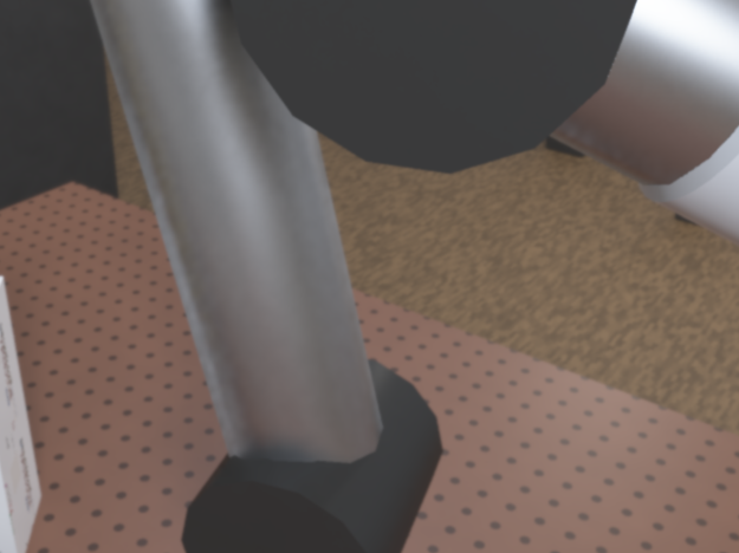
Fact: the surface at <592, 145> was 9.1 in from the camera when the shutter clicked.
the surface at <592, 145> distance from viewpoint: 9.1 in.
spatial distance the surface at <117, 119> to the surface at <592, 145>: 118 in.
